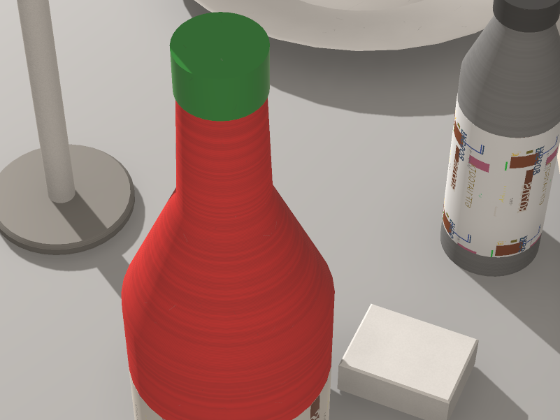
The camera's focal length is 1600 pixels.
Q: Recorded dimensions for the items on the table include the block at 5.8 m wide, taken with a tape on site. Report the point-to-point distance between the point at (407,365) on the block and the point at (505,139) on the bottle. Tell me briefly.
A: About 11.5 cm apart.
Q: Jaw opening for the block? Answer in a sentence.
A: I think there's been a mix-up: it looks like 5.8 cm, not 5.8 m.
